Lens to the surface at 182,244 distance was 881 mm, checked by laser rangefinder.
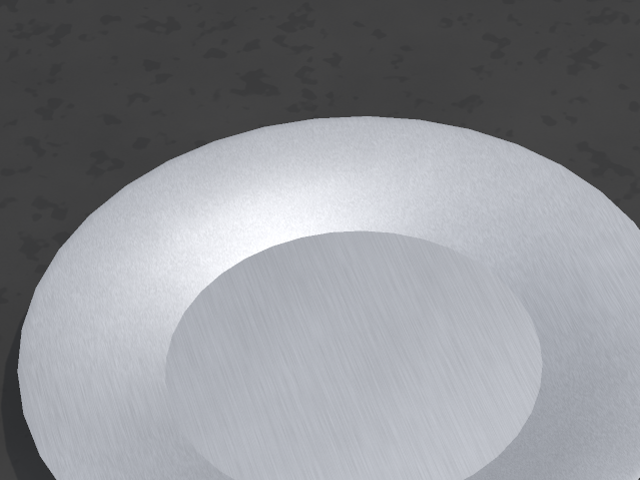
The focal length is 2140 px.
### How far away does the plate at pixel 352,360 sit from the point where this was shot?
839 mm

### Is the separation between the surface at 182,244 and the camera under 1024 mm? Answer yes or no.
yes

